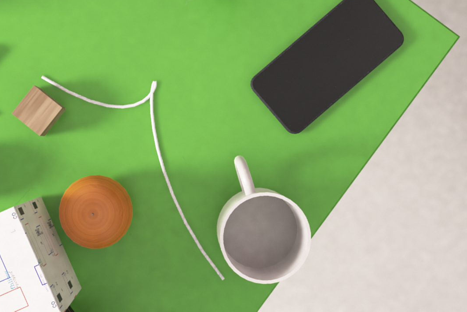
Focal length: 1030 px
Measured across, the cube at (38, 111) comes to 39mm.
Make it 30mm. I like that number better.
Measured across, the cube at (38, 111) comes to 39mm.
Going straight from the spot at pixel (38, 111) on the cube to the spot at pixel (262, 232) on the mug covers 256mm.
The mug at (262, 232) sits 1047mm from the camera.
